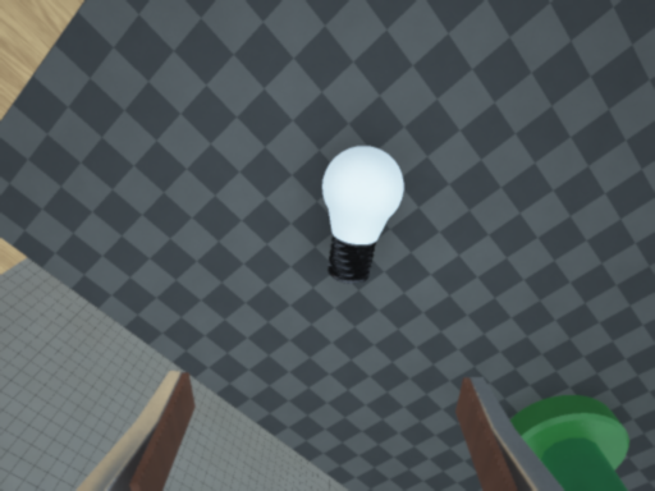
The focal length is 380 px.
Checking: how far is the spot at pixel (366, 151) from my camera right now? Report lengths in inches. Around 7.5 in
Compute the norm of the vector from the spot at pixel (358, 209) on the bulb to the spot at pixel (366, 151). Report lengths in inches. Around 1.1 in
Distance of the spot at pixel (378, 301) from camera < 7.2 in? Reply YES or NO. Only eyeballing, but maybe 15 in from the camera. NO
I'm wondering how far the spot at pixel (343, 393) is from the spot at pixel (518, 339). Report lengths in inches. Around 5.4 in
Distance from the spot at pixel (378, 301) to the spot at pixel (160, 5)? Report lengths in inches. Around 8.2 in
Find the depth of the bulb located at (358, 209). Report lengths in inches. Around 7.4 in
